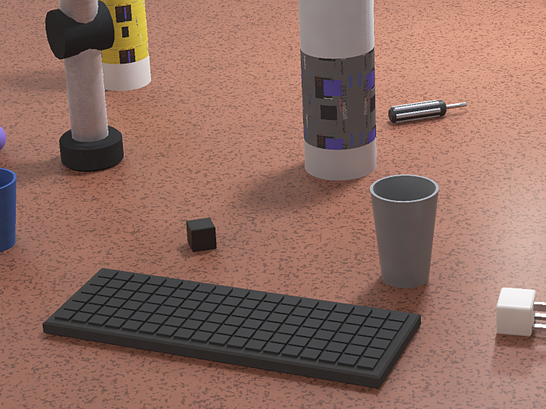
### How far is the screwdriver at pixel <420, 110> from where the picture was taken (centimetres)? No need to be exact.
212 cm.

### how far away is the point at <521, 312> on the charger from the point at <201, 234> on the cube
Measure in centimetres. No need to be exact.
39 cm.

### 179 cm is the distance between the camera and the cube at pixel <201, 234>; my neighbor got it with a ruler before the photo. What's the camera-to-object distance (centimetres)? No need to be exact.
179 cm.

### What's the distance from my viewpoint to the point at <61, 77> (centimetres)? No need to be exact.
234 cm.

